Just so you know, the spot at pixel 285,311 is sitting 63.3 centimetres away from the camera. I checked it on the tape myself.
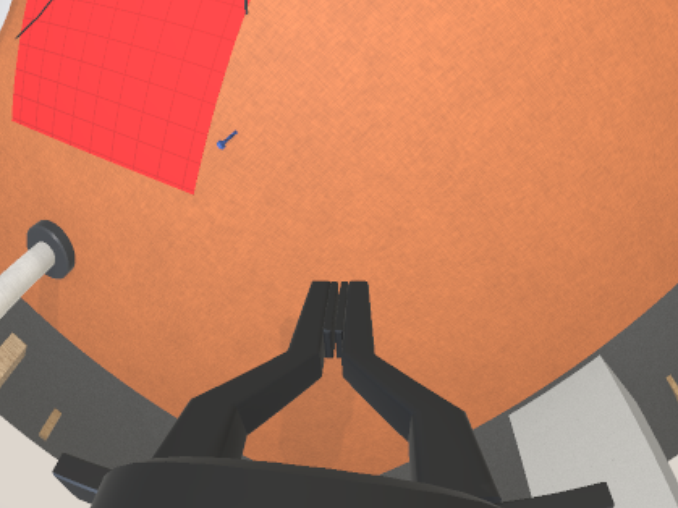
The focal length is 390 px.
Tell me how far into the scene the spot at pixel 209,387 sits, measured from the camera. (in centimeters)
That's 76 centimetres.
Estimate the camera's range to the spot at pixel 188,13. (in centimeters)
That's 40.7 centimetres.
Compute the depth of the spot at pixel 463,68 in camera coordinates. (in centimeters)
That's 42.2 centimetres.
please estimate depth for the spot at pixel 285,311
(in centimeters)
It's 63.3 centimetres away.
